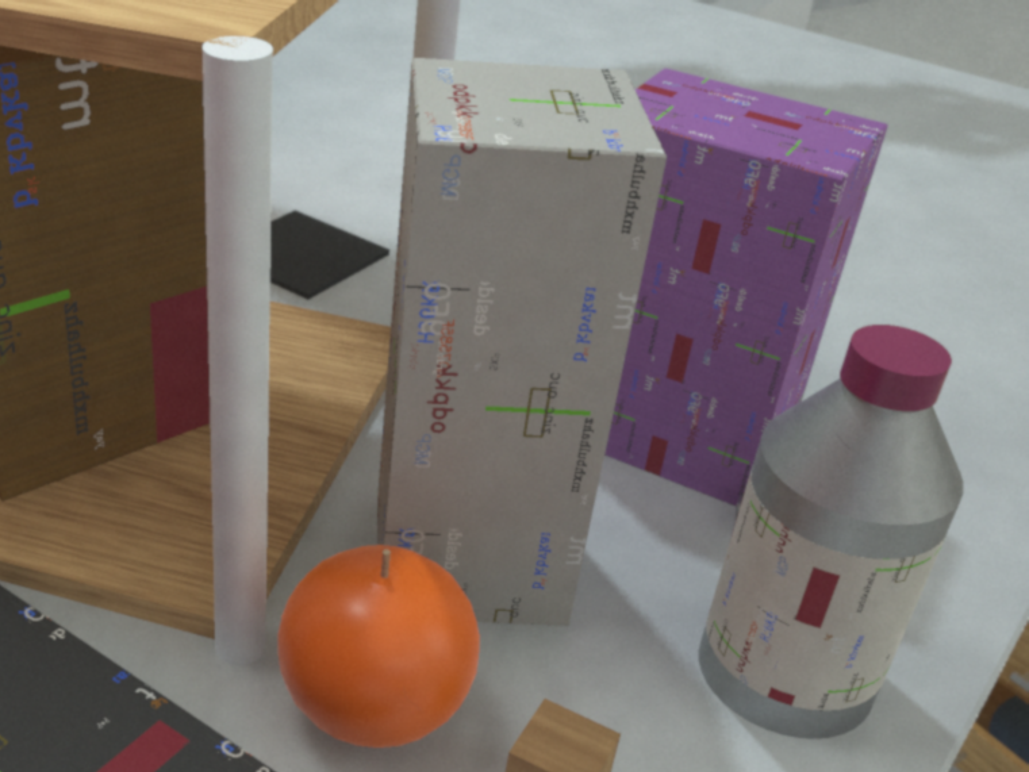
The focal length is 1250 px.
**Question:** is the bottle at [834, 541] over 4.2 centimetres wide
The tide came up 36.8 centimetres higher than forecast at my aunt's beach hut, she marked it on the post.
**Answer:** Yes.

